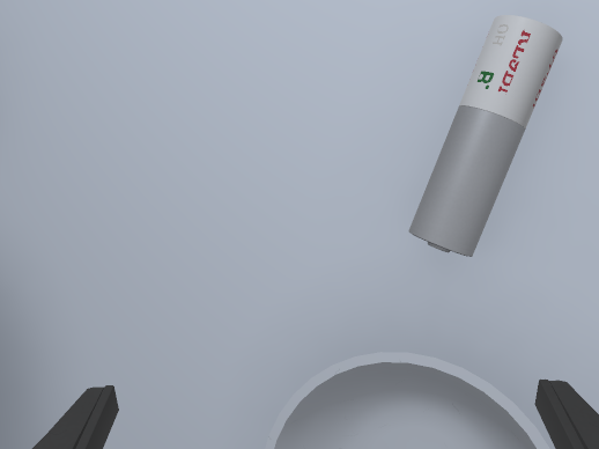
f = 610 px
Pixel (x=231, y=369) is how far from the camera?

22.8 cm.

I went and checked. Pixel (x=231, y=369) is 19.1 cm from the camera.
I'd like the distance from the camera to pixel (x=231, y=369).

19.1 cm.

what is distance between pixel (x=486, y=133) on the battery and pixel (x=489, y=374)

6.4 cm.

